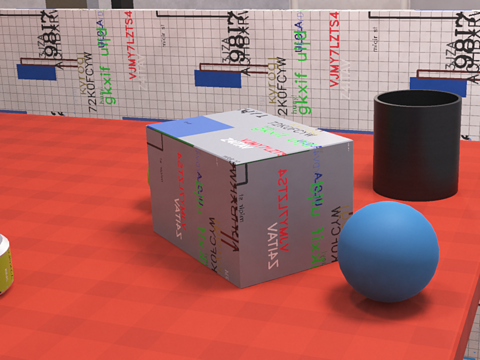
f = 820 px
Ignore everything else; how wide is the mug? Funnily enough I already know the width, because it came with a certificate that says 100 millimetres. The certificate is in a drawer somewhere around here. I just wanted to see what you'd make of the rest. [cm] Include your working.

True span ≈ 10.0 cm (given)
There's nothing to calculate: the width is 10.0 cm.
